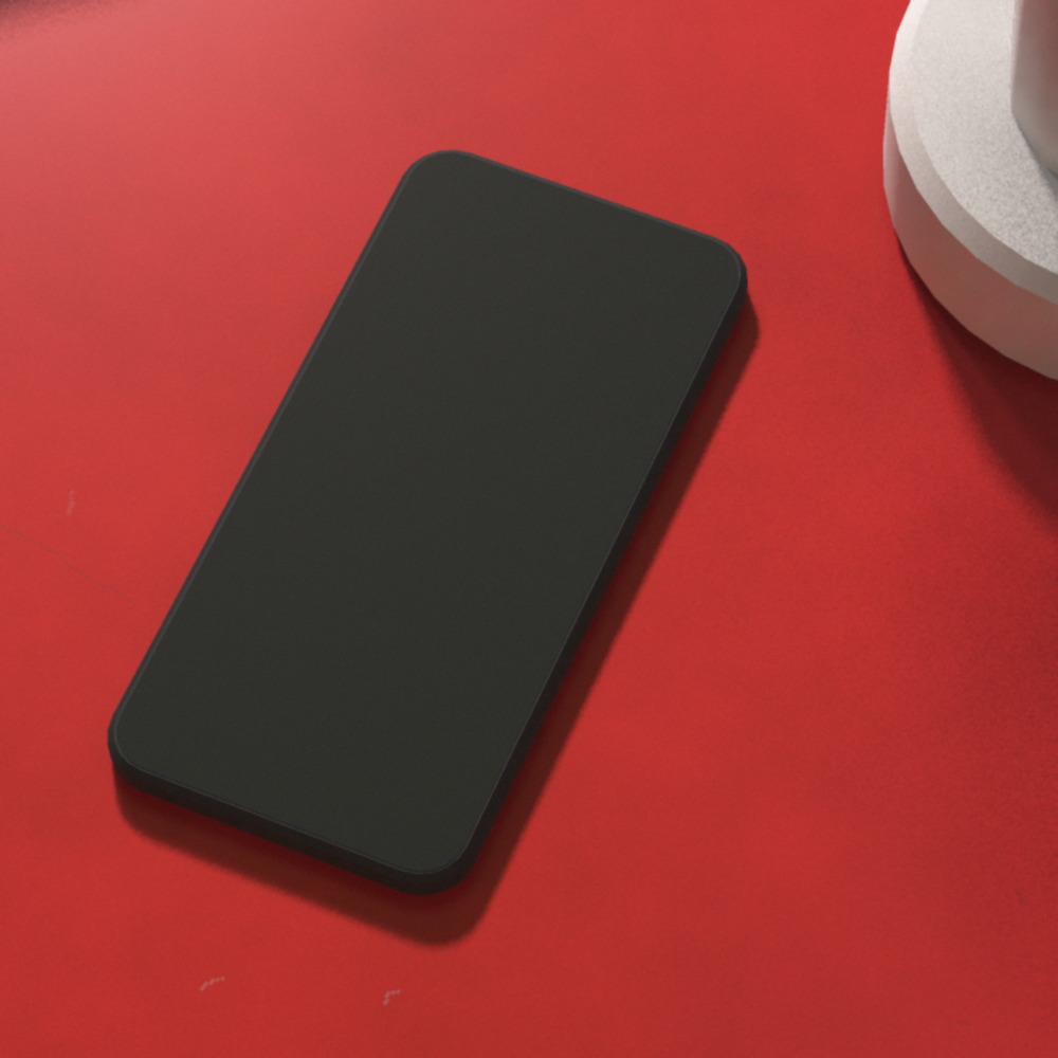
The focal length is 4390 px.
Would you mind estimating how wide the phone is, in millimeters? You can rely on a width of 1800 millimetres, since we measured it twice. It looks closer to 78 millimetres, so I'd double-check that 1800 millimetres.
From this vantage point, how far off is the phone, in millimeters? Somewhere near 885 millimetres.
